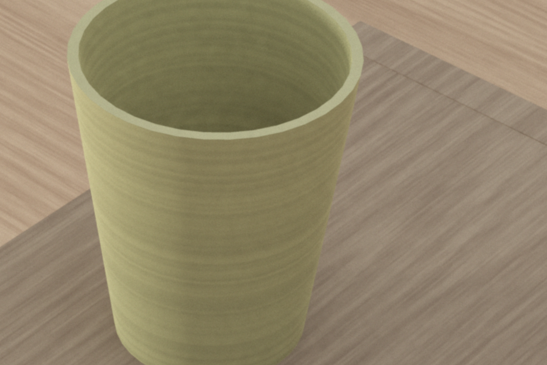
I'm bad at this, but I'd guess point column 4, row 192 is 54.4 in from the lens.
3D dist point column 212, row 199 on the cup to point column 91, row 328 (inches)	3.4
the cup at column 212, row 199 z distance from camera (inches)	23.3
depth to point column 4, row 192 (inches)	61.2
